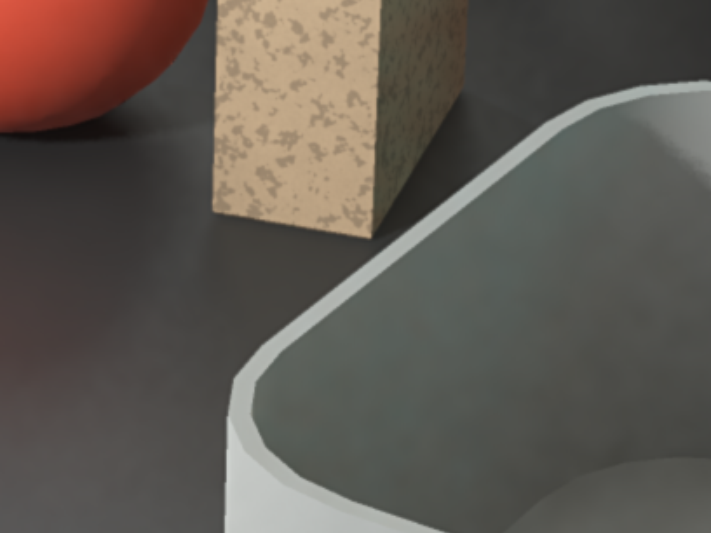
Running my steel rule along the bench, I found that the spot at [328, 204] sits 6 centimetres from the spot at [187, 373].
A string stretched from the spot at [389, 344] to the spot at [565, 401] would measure 7 centimetres.
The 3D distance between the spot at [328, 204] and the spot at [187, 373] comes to 6 centimetres.
